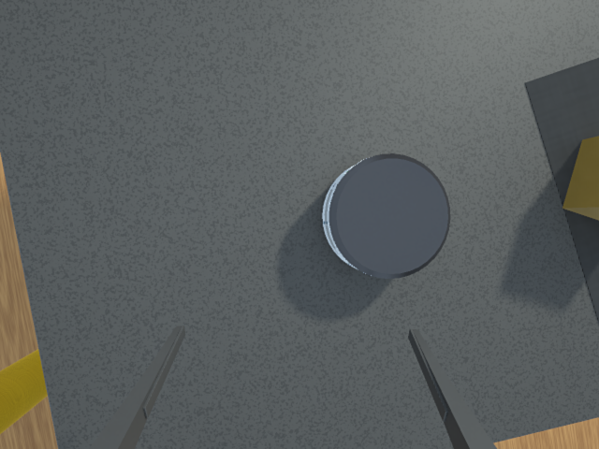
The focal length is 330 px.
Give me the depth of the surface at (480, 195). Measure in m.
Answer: About 0.261 meters.
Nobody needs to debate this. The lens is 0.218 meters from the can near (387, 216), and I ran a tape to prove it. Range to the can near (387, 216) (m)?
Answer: 0.218 meters, as you mentioned.
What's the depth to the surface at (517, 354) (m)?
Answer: 0.268 meters from the camera.
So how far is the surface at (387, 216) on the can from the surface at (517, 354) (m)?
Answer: I get 0.17 meters.
